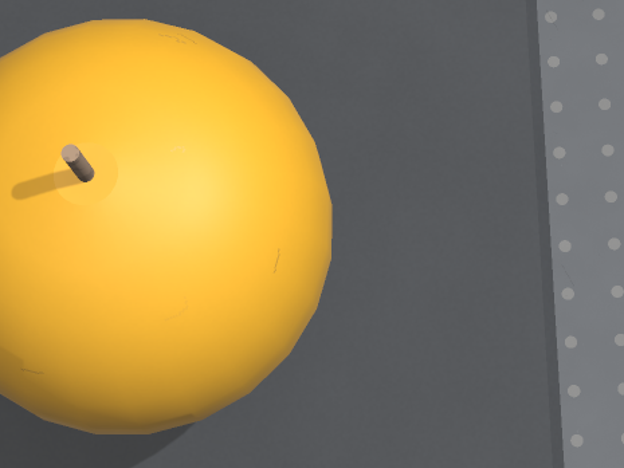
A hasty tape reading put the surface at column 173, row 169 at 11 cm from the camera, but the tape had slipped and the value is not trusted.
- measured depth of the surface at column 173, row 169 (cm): 27.1
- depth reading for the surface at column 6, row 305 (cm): 27.3
